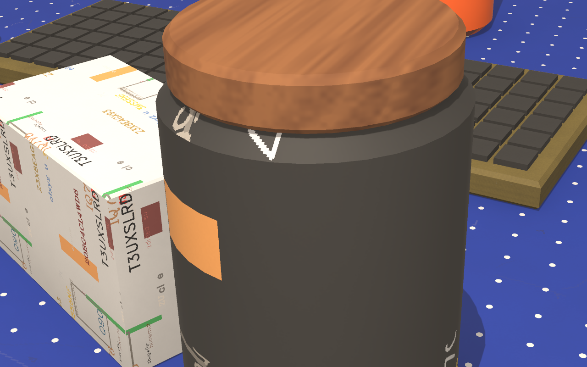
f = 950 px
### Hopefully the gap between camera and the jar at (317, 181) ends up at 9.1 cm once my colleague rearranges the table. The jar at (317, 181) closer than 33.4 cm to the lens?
yep

